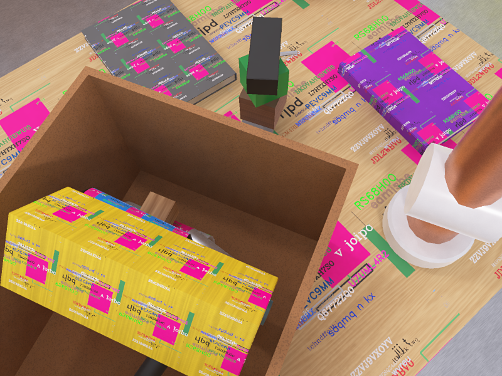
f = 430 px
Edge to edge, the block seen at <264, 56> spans 37 millimeters.
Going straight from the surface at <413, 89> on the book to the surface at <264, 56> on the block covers 278 millimeters.
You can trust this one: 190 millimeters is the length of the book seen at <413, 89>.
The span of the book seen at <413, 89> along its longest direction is 190 millimeters.
